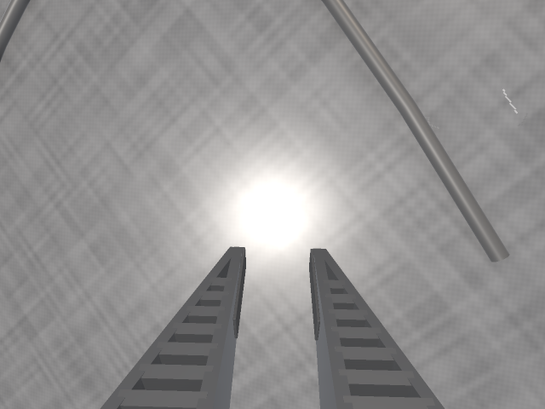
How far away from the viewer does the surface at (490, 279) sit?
Estimated at 9.2 cm.
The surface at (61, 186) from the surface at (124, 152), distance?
The distance is about 2.9 cm.
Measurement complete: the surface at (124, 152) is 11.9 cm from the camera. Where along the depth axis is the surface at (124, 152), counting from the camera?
11.9 cm from the camera.
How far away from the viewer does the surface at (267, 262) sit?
10.8 cm from the camera.
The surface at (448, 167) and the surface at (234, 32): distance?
It comes to 7.2 cm.
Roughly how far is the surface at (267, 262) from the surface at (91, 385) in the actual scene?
I get 8.2 cm.
